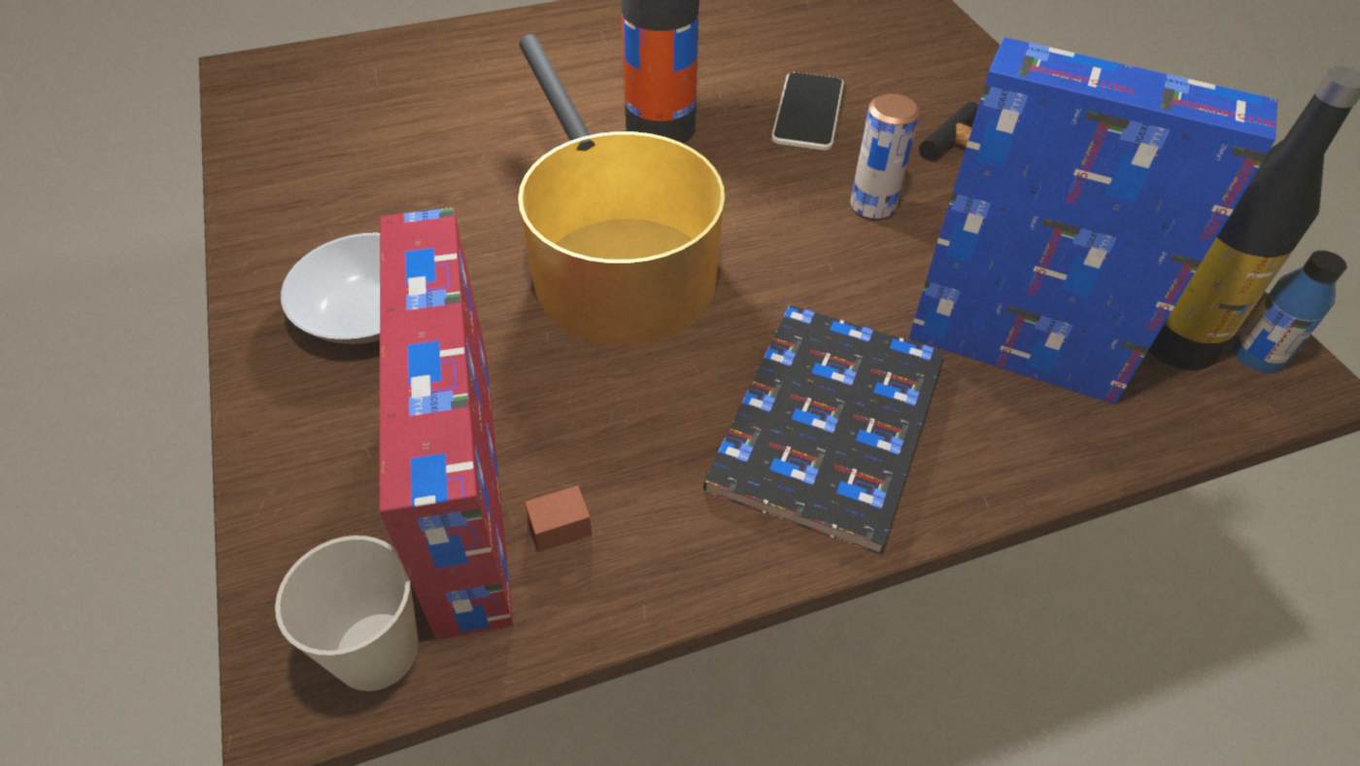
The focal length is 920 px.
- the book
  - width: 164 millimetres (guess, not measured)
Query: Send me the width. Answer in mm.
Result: 160
